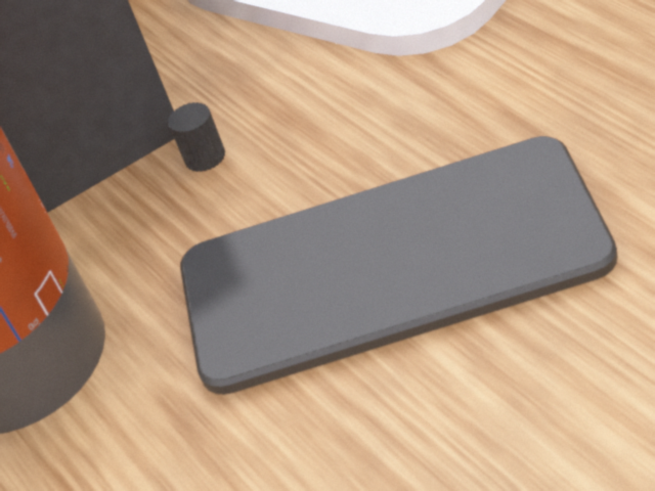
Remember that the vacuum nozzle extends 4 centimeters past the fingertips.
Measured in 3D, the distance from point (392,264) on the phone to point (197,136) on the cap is 11 centimeters.
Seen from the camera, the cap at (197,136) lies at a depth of 57 centimeters.
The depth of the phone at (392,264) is 51 centimeters.
